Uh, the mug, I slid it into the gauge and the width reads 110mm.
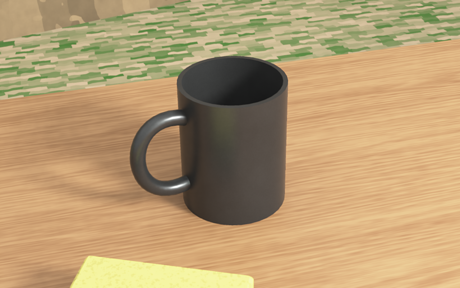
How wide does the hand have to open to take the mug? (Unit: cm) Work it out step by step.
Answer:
Physical size ≈ 11.0 cm, as given
So the width is 11.0 cm.
